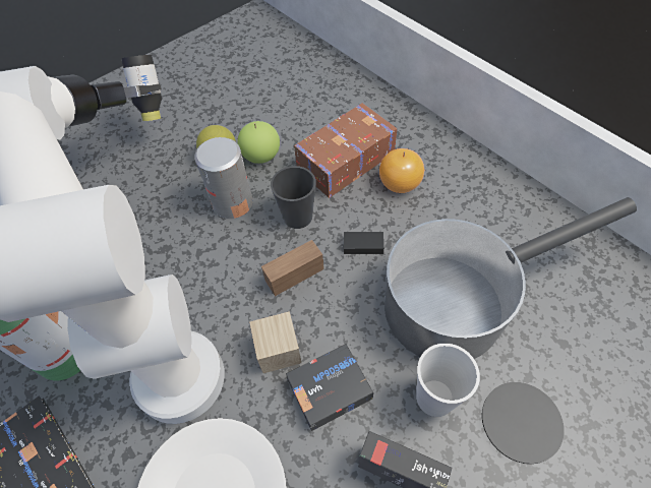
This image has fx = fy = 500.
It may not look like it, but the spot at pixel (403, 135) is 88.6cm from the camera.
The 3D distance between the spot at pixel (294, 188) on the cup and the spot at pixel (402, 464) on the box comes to 42.6cm.
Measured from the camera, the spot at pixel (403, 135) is 88.6cm away.
